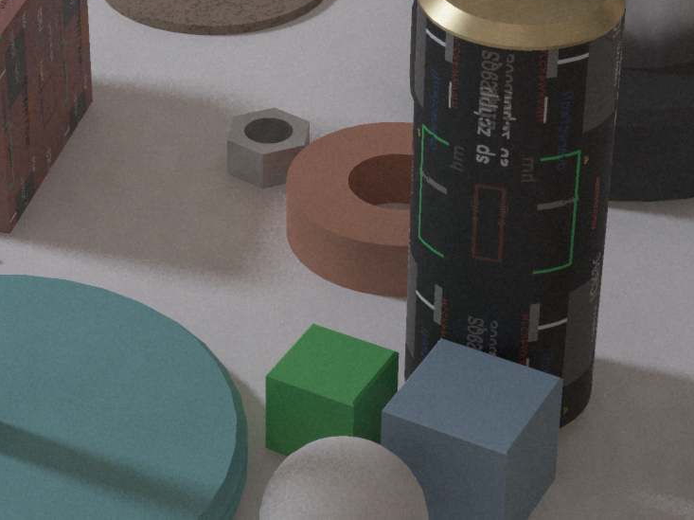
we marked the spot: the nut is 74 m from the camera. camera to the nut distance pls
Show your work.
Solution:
74 m can't be right, so I'll go by the picture.
True size ≈ 2.4 cm
Opposite edges: (229, 132), (293, 157)
Size in the image = √((293 − 229)² + (157 − 132)²) = 69 px
Focal length ≈ 2250 px
Distance from the camera = focal length × true size / size in the image = 2250 × 2.4 / 69 = 78.3 cm
